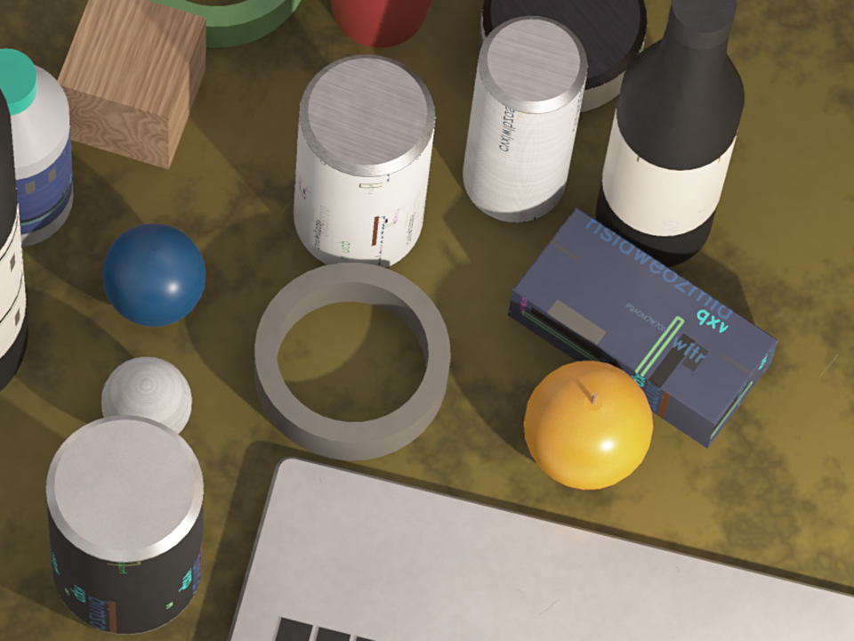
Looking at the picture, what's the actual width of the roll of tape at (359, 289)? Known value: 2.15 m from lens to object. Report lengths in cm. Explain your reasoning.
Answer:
Depth = 215.0 cm (given)
Edges: (254, 347), (448, 375)
Apparent size = √((448 − 254)² + (375 − 347)²) = 196 px
Focal length ≈ 4320 px
True size = depth × apparent size / focal length = 215.0 × 196 / 4320 = 9.8 cm
